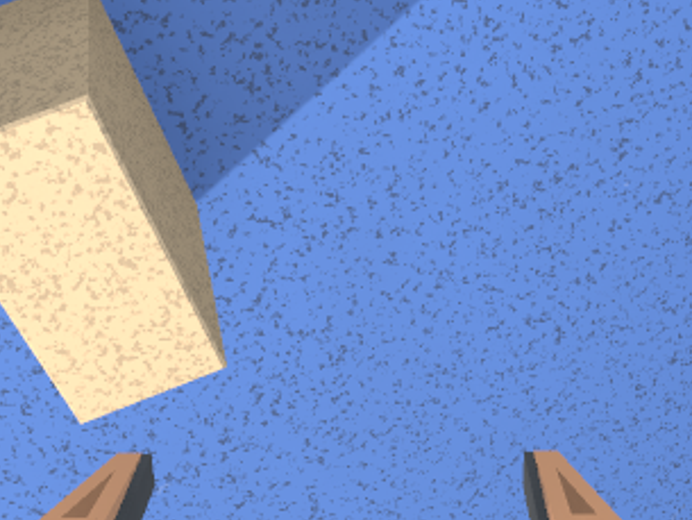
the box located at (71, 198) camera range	0.196 meters
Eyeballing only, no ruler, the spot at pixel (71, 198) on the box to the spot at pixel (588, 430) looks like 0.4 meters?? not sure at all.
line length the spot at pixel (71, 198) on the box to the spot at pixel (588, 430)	0.252 meters
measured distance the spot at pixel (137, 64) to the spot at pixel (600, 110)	0.142 meters
